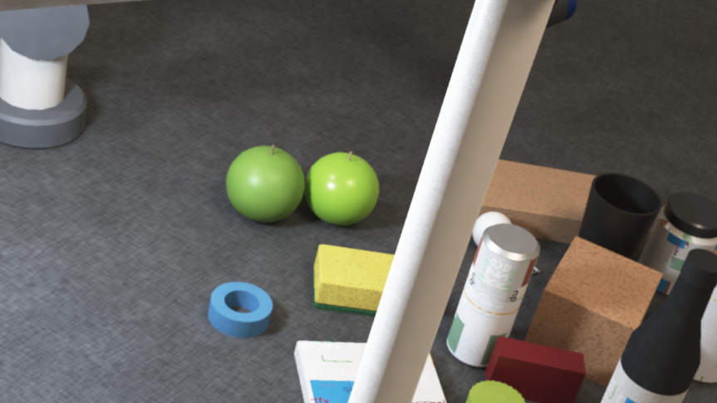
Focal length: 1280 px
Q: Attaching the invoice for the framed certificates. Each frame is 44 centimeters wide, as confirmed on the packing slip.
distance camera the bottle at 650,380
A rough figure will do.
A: It's roughly 103 centimeters from the lens.
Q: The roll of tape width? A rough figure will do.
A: Somewhere near 5 centimeters.
